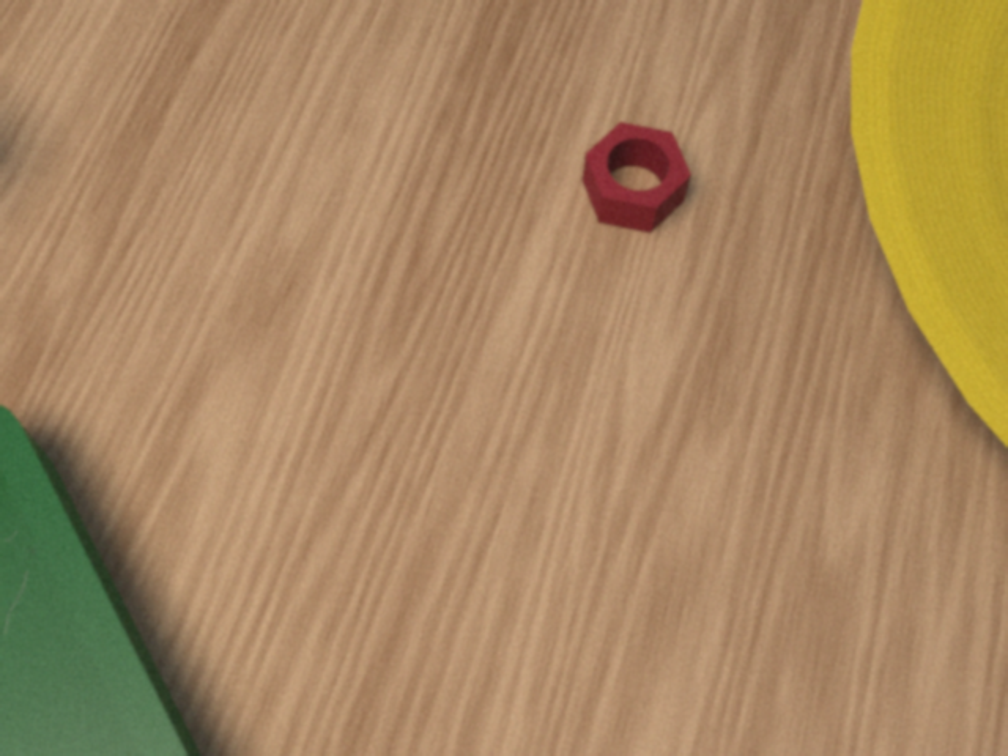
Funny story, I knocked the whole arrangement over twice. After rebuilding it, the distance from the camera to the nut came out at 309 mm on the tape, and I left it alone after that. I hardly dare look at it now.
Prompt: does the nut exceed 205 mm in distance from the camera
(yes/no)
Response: yes

